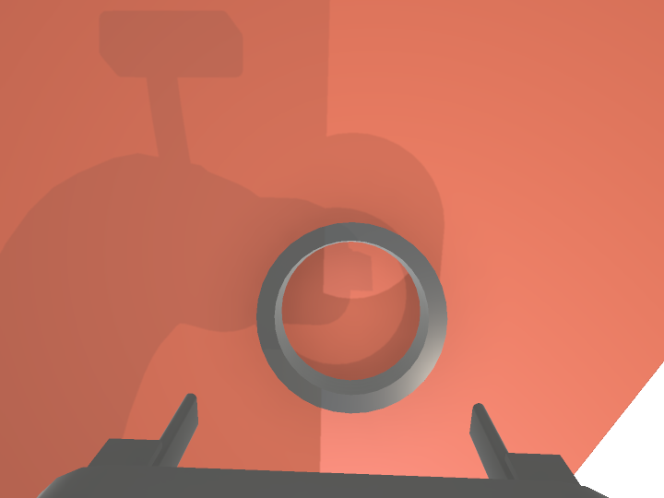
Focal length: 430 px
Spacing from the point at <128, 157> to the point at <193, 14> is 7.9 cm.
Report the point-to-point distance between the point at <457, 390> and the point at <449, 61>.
16.2 cm
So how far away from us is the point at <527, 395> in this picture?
20.8 cm
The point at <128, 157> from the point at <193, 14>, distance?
7.9 cm
